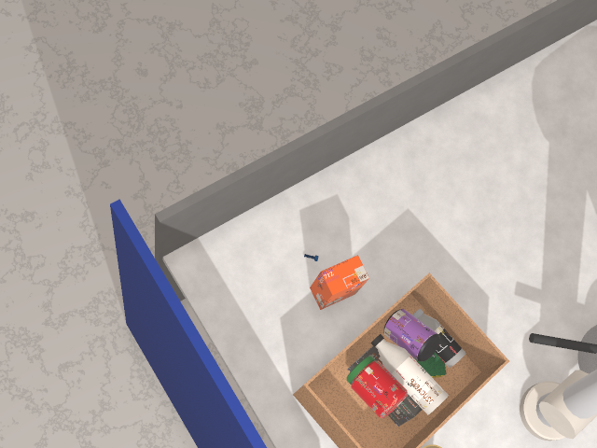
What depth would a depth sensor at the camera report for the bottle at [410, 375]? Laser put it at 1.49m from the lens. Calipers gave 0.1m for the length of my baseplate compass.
No need to estimate: it's 1.49m.
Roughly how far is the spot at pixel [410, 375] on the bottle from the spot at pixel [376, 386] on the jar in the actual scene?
Straight line: 0.07m.
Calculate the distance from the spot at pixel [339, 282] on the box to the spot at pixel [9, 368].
I get 0.81m.
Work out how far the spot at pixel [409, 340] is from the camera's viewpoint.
It's 1.53m away.
